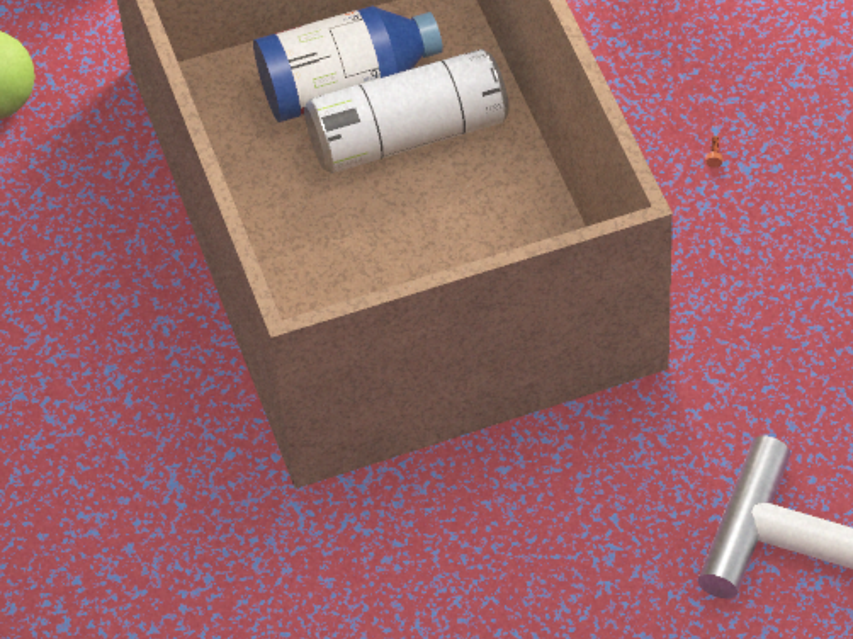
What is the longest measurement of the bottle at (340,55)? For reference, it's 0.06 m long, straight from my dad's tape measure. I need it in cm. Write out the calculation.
Actual size ≈ 6.0 cm (your figure)
Answer: 6.0 cm
